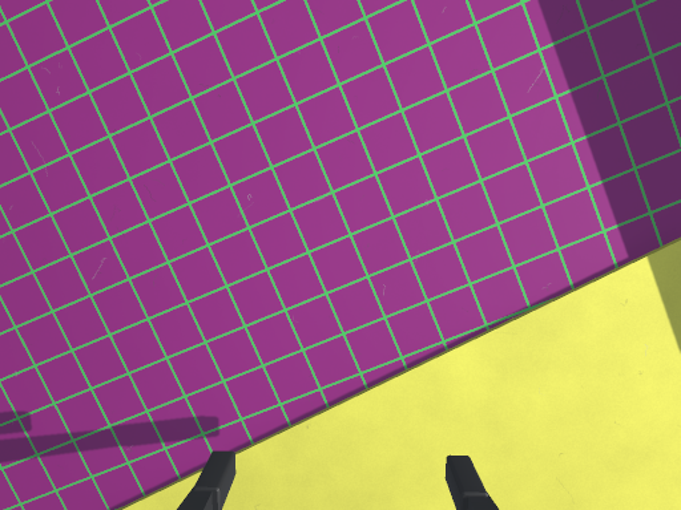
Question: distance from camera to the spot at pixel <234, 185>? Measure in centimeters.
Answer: 16.9cm

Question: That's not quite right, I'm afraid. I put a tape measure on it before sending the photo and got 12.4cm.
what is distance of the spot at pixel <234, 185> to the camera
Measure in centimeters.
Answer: 12.4cm

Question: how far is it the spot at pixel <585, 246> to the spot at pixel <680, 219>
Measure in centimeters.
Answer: 2.7cm

